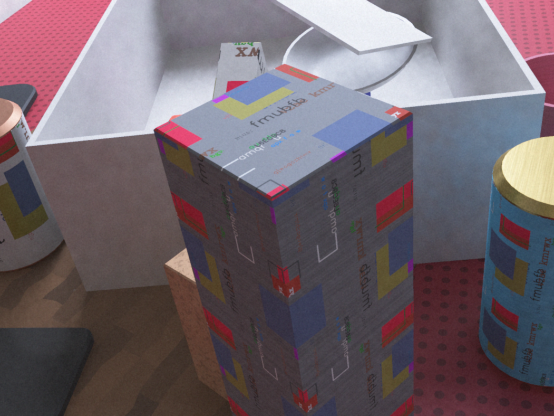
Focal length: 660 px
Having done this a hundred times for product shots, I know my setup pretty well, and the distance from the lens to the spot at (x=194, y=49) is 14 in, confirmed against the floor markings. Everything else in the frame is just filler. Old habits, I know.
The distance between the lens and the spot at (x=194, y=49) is 14 in.
